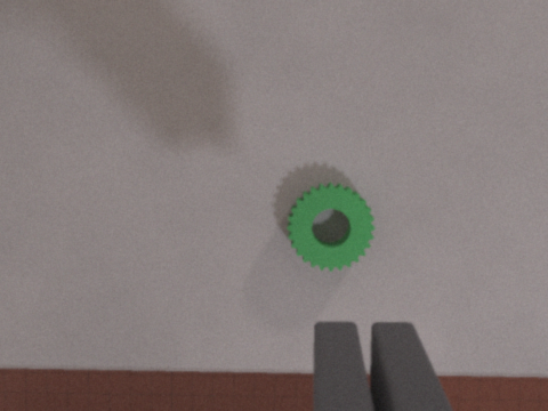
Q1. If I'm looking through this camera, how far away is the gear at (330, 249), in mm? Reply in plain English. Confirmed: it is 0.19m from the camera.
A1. The depth is 190 mm.

